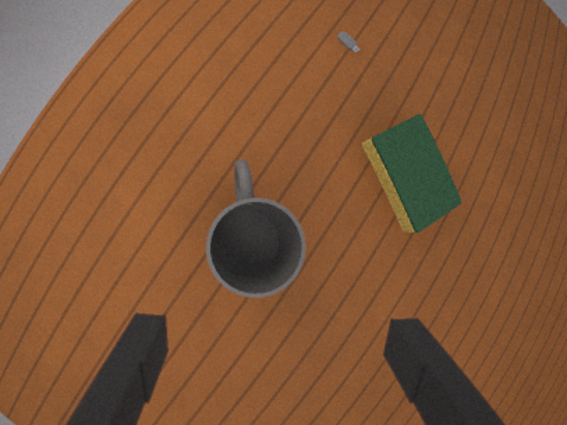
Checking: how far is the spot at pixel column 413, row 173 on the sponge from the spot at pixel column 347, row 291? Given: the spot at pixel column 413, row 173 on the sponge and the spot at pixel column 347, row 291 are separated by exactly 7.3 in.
7.3 in
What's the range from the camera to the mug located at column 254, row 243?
18.2 in
